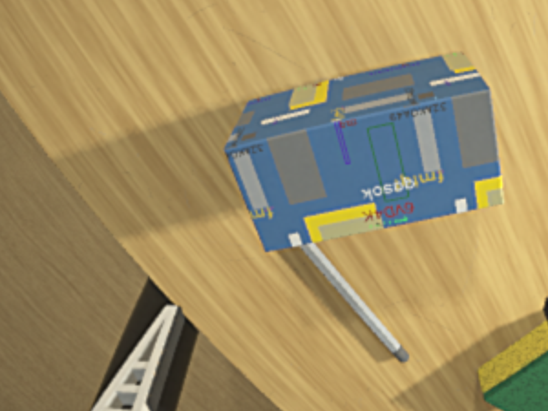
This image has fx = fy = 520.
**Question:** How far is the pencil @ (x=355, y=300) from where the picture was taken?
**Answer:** 300 mm

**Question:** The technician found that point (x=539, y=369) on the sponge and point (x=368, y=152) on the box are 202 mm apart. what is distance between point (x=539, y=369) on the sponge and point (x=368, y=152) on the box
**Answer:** 202 mm

